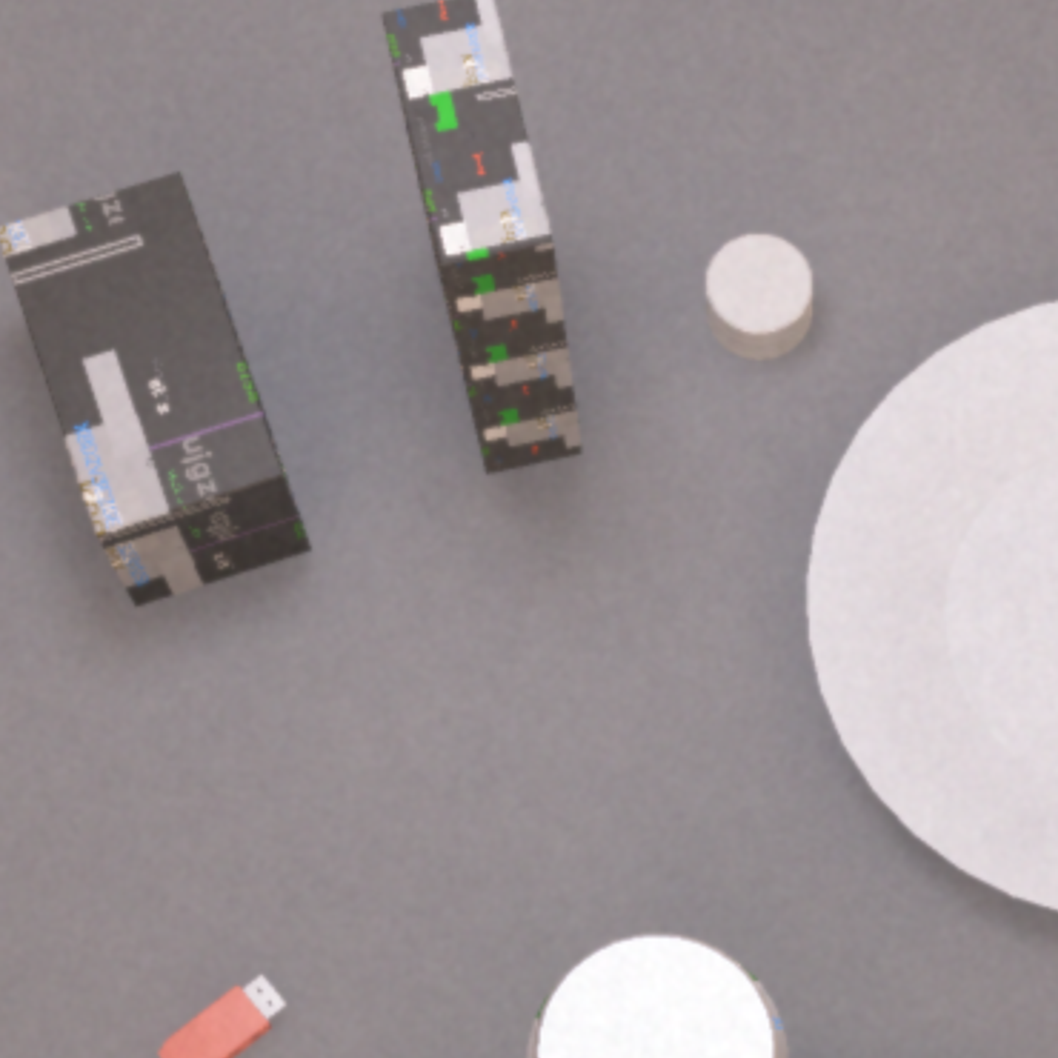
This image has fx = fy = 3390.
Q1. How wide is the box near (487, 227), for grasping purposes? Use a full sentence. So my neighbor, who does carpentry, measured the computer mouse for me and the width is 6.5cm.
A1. Edge to edge, the box near (487, 227) spans 3.7cm.

